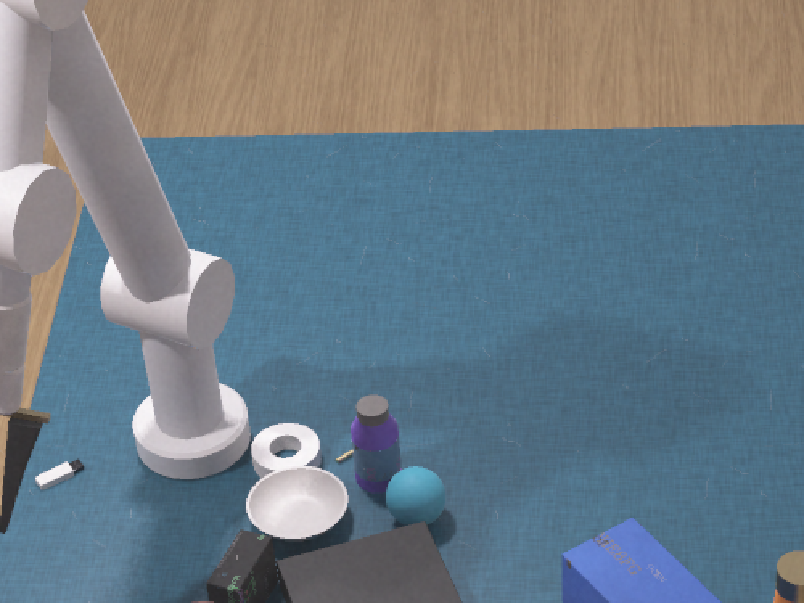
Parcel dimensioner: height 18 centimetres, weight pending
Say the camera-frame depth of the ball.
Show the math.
Real span ≈ 5.4 cm
Opposite edges: (386, 496), (444, 496)
Apparent span = 444 − 386 = 58 px
Focal length ≈ 2260 px
Depth = focal length × real span / apparent span = 2260 × 5.4 / 58 = 210.4 cm
